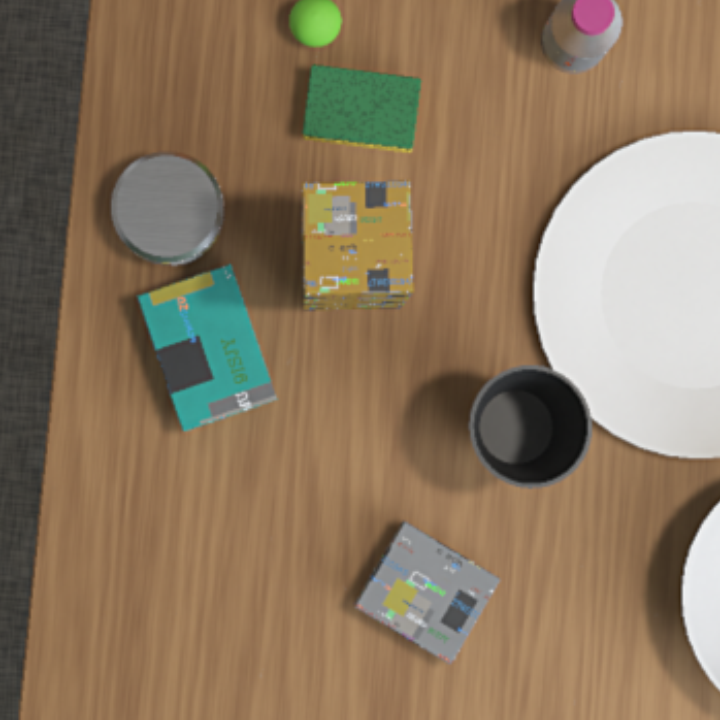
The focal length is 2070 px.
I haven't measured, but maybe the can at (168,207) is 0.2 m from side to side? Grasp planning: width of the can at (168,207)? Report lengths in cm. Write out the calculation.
Depth ≈ 156.4 cm
Opposite edges: (129, 247), (208, 168)
Apparent size = √((208 − 129)² + (247 − 168)²) = 112 px
Real size = depth × apparent size ÷ focal length = 156.4 × 112 ÷ 2070 = 8.5 cm
